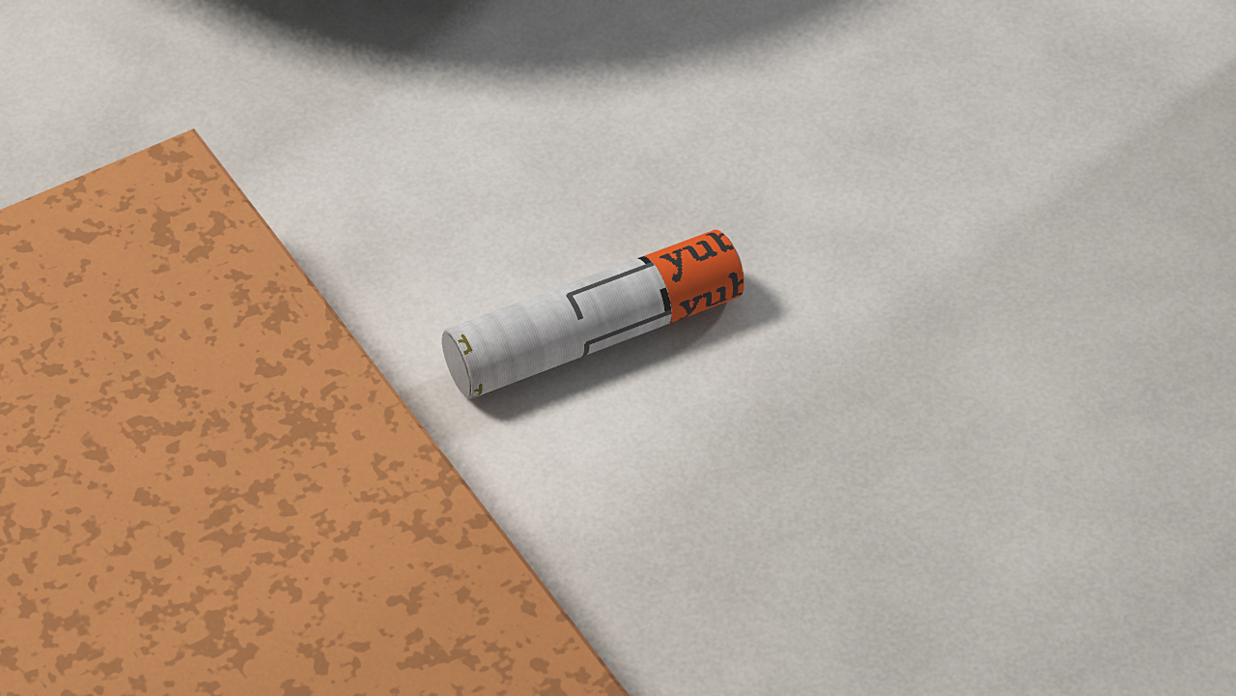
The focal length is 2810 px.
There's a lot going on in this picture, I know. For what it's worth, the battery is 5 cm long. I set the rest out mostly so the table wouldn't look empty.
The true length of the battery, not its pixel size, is 5 cm.
